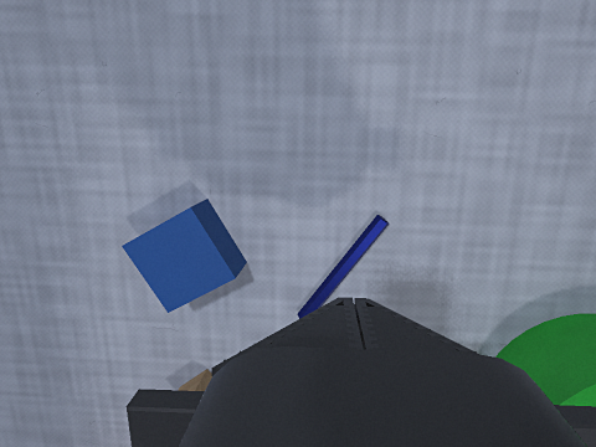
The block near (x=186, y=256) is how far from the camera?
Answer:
approximately 0.18 metres
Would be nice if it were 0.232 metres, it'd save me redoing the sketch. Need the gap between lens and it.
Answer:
approximately 0.18 metres
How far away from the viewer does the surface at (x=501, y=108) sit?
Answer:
approximately 0.168 metres
